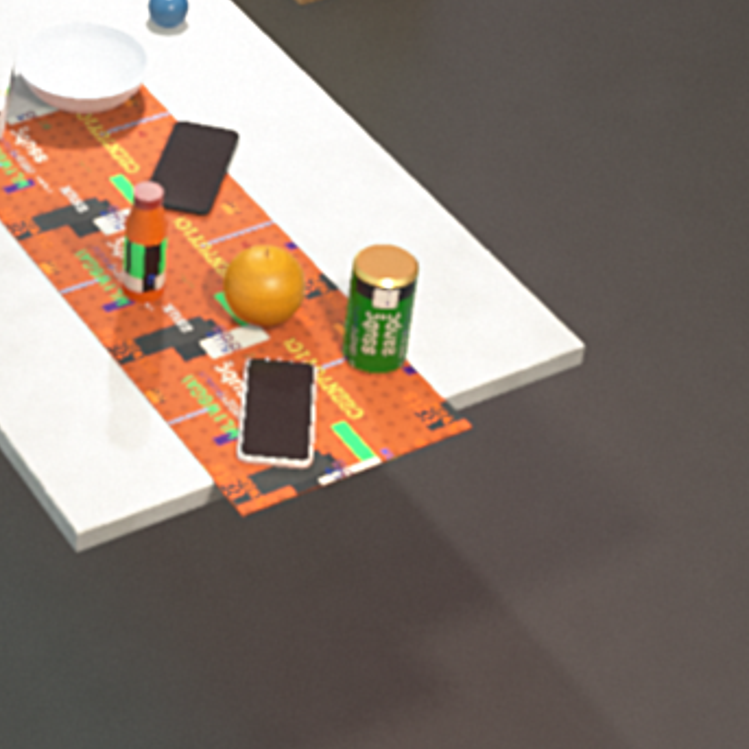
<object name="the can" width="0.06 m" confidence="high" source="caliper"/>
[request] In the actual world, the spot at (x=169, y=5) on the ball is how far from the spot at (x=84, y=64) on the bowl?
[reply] 0.13 m.
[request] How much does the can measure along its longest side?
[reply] 0.13 m.
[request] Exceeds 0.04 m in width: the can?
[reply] Yes.
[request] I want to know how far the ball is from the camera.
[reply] 2.83 m.
